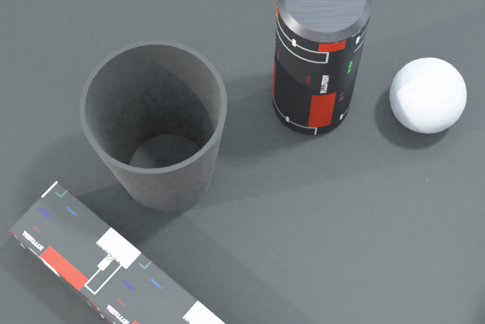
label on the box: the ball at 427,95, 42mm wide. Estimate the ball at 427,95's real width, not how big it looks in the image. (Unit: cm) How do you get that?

True size ≈ 4.2 cm (from the question)
There's nothing to calculate: the width is 4.2 cm.
